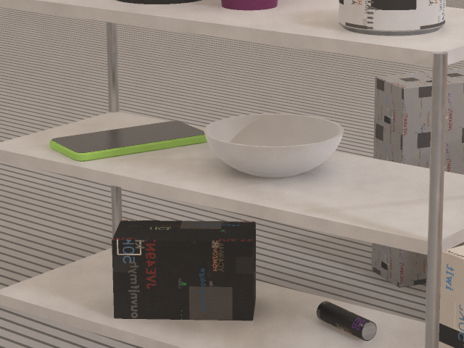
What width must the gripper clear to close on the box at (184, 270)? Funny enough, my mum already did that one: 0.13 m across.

0.13 m

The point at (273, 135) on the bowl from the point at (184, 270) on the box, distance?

approx. 0.15 m

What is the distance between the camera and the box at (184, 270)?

approx. 1.4 m

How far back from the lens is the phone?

approx. 1.43 m

